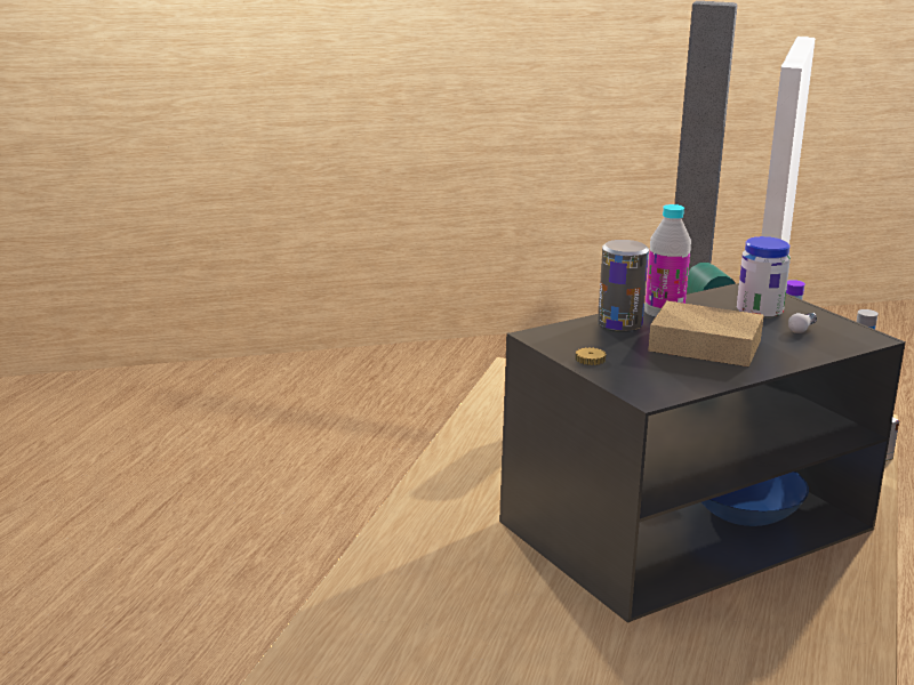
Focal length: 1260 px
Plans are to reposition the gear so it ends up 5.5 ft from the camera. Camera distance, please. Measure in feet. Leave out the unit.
5.6
